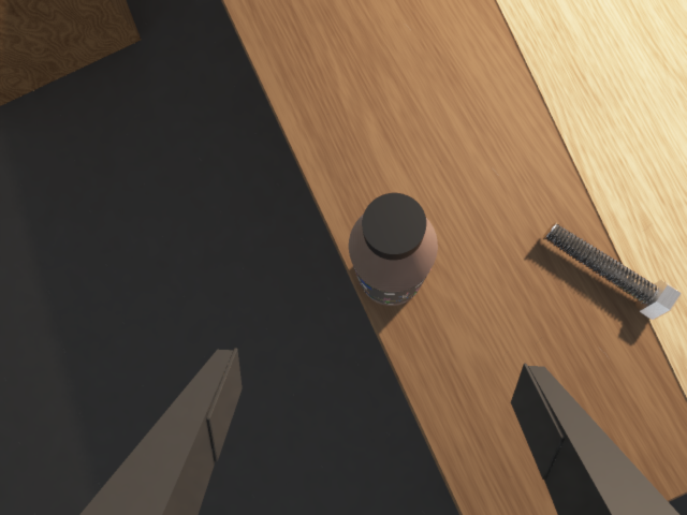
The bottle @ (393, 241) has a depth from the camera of 18.5 centimetres.
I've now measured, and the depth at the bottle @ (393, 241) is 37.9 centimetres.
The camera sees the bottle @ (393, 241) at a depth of 37.9 centimetres.
